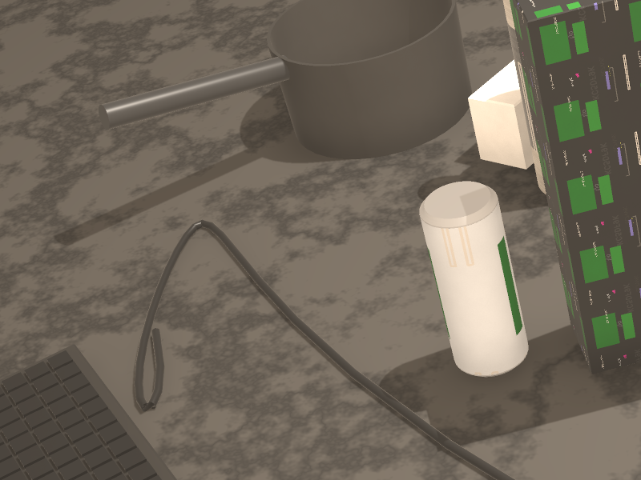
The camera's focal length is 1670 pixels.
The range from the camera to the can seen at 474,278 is 111 cm.
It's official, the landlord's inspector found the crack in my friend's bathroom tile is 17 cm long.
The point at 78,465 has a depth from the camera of 116 cm.
